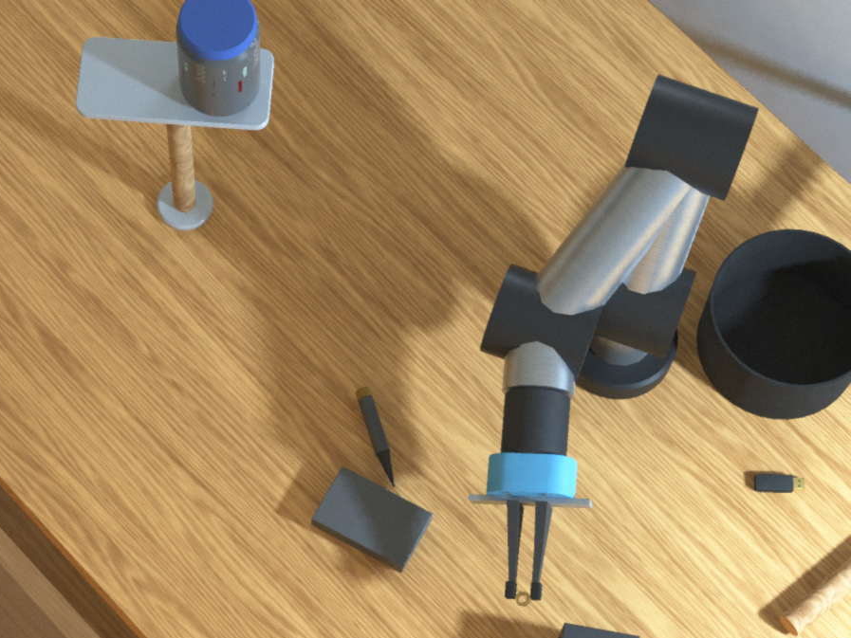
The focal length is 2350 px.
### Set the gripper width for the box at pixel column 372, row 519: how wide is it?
The span of the box at pixel column 372, row 519 from edge to edge is 7 cm.

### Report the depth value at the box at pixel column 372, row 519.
The range from the camera to the box at pixel column 372, row 519 is 231 cm.

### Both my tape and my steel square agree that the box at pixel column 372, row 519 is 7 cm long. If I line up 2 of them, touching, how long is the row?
That comes to 14 cm.

